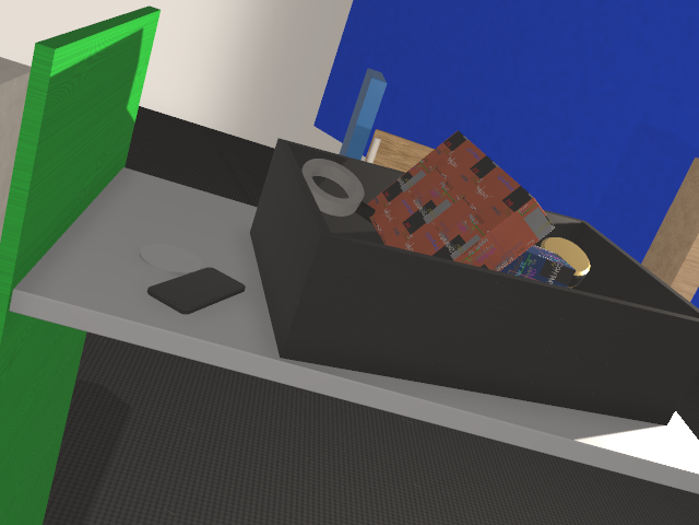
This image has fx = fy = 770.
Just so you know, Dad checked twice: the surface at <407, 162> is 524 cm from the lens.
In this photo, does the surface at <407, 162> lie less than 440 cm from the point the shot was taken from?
No.
